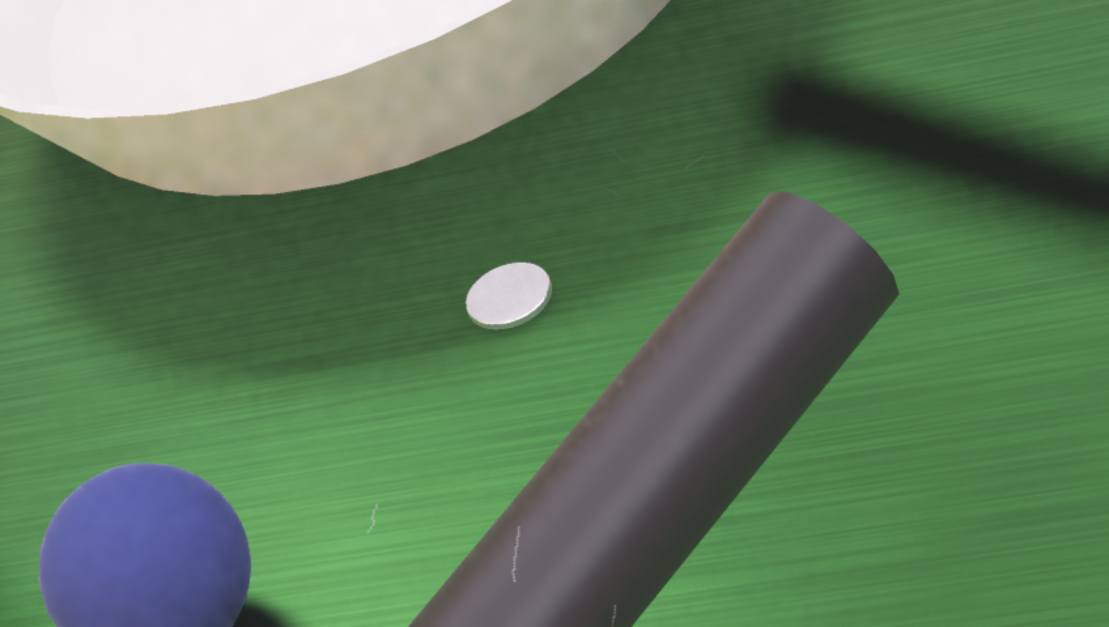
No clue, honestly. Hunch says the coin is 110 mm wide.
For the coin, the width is 18 mm.
